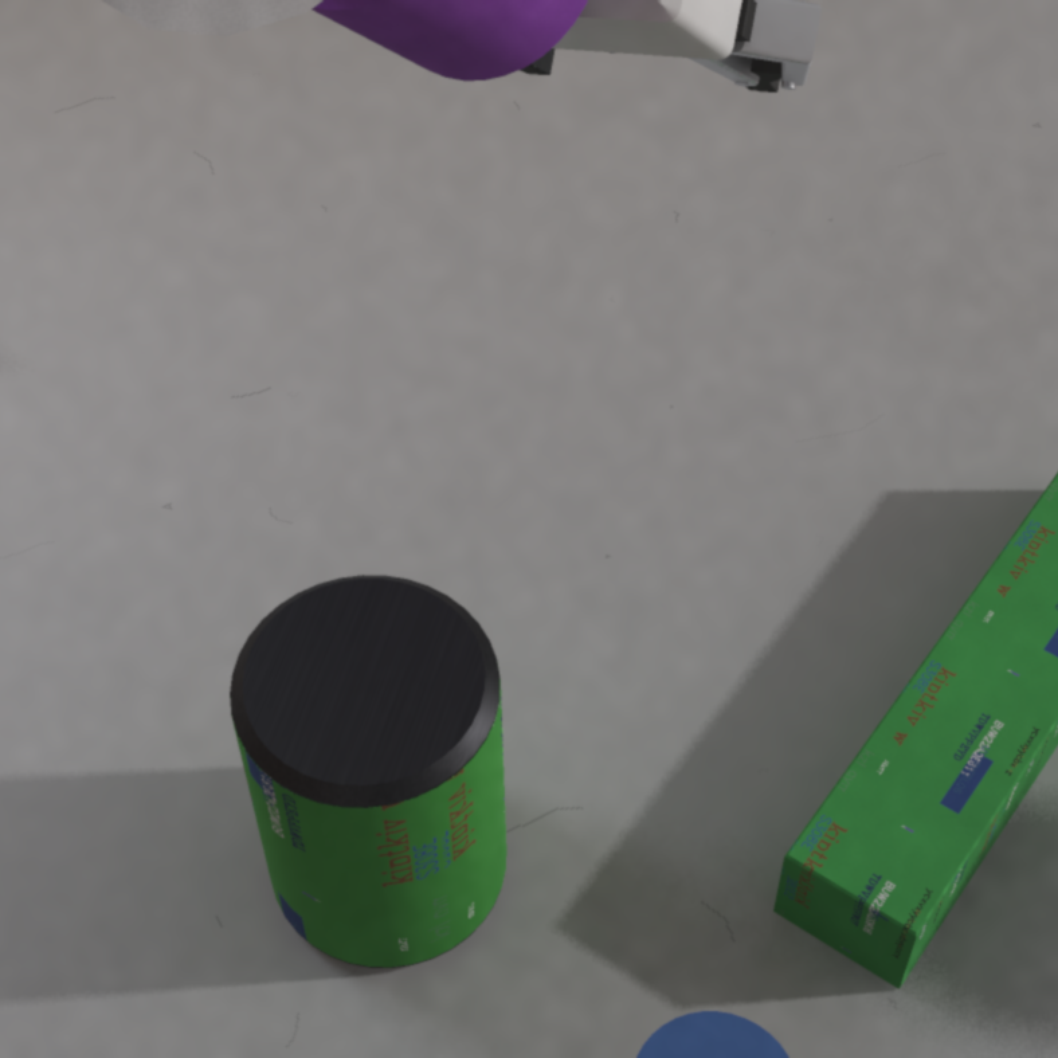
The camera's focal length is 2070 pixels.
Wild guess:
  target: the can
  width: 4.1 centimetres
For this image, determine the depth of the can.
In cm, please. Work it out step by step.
True size ~ 7.1 cm
Endpoints: (246, 775), (502, 766)
Apparent size = sqrt((502 - 246)**2 + (775 - 766)**2) = 256 px
Depth = focal length * true size / apparent size = 2070 * 7.1 / 256 = 57.4 cm
